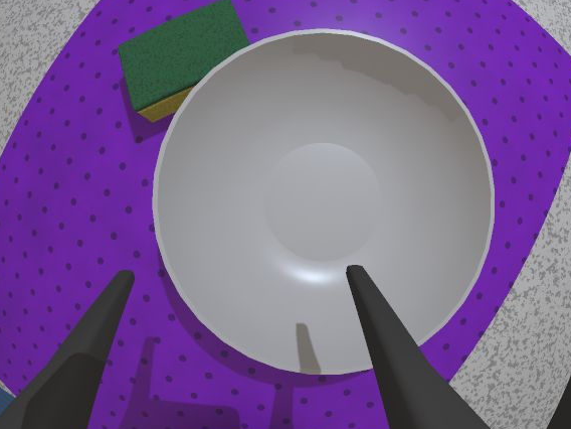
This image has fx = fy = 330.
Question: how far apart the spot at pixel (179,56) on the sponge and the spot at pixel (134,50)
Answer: Around 1.4 inches, point to point.

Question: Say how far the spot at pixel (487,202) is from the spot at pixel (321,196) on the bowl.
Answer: Somewhere around 4.2 inches.

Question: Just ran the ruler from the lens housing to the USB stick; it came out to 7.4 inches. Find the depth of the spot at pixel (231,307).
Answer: I'd estimate 7.3 inches.

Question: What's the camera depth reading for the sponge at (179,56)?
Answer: The sponge at (179,56) sits about 7.5 inches away.

